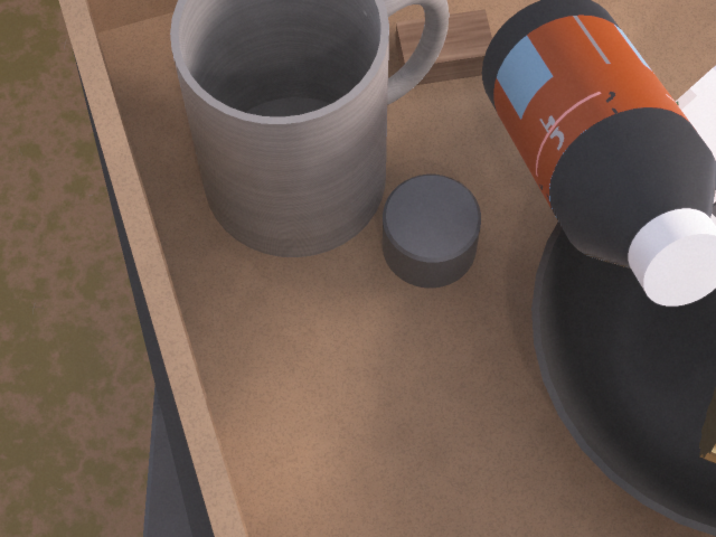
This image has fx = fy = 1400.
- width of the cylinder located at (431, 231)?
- Approximately 3.9 cm.
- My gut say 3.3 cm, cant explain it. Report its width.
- 3.9 cm wide.
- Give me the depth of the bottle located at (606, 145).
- The bottle located at (606, 145) sits about 45.9 cm away.
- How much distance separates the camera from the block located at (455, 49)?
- Roughly 62.2 cm from the viewpoint.
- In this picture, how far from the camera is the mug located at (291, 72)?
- About 60.7 cm from the camera.
